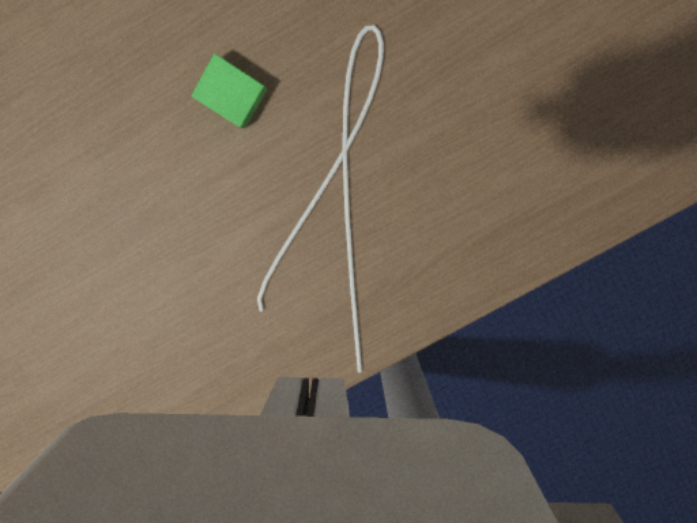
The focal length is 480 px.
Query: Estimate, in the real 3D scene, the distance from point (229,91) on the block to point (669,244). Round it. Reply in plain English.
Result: The segment joining point (229,91) on the block and point (669,244) has a length of 114cm.
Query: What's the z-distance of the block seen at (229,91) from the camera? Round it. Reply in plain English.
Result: Along the camera's viewing axis, the block seen at (229,91) is 37cm out.
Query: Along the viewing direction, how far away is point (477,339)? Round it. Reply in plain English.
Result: The camera sees point (477,339) at a depth of 118cm.
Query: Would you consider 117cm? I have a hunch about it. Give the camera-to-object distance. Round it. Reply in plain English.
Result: Point (477,339) sits 118cm from the camera.
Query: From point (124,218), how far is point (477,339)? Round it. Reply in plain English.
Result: A string stretched from point (124,218) to point (477,339) would measure 94cm.
